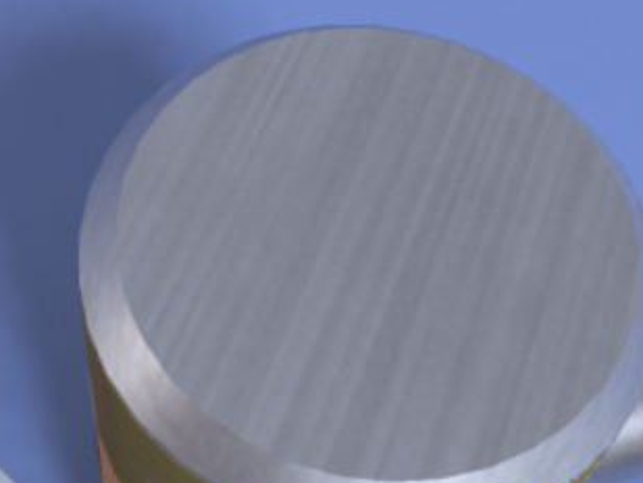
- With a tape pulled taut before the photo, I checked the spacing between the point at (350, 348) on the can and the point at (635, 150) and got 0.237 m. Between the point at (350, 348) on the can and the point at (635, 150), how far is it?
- Between the point at (350, 348) on the can and the point at (635, 150), the distance is 0.237 m.
